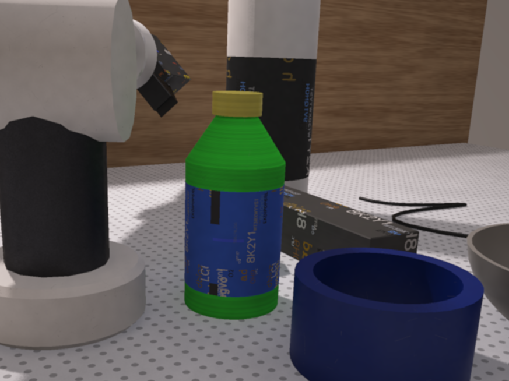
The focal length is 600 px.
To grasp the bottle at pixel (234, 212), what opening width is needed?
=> I'd estimate 5.9 centimeters.
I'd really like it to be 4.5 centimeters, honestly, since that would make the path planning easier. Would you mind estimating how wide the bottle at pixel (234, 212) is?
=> 5.9 centimeters wide.
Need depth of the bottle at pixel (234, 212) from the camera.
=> Maybe 35 centimeters.
